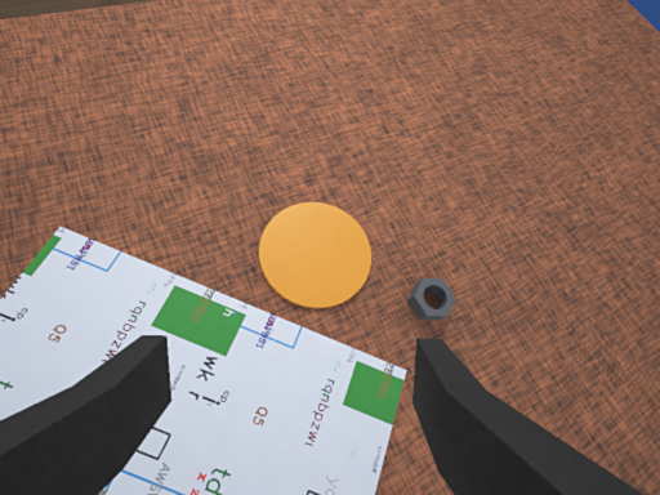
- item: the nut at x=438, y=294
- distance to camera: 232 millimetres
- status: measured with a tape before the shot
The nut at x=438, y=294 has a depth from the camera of 232 millimetres.
